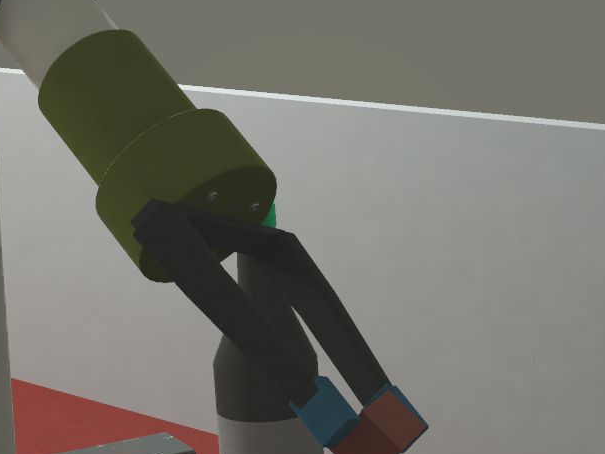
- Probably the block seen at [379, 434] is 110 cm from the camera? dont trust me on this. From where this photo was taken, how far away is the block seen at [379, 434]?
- around 85.3 cm
